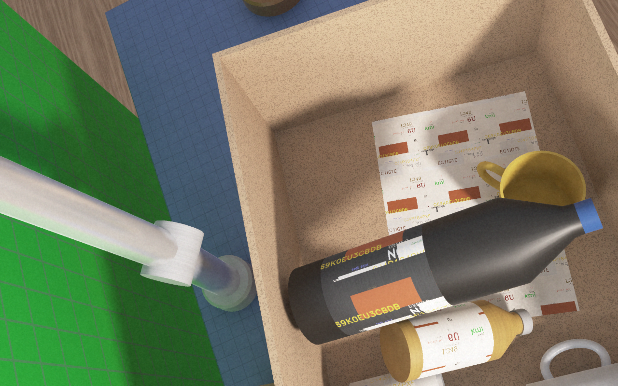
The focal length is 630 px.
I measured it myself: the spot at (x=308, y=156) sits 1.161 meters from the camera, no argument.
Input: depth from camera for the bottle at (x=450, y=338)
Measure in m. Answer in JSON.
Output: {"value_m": 0.864}
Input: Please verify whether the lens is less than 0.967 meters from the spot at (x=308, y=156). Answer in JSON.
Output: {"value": false}
